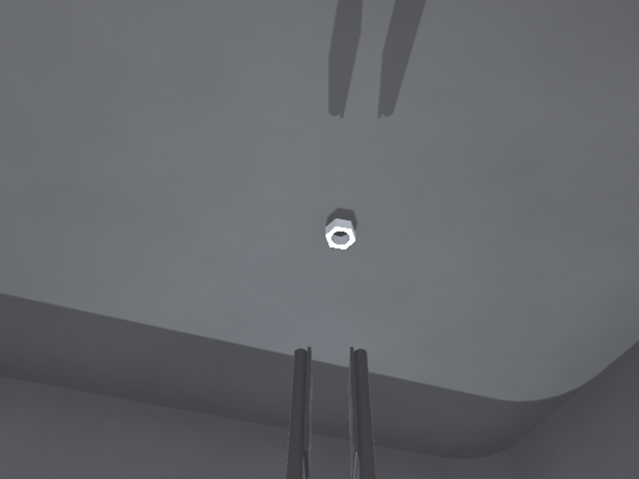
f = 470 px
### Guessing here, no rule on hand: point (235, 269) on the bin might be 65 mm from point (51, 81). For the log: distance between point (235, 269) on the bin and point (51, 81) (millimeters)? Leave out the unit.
88

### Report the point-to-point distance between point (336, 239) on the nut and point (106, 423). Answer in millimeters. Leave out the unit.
159

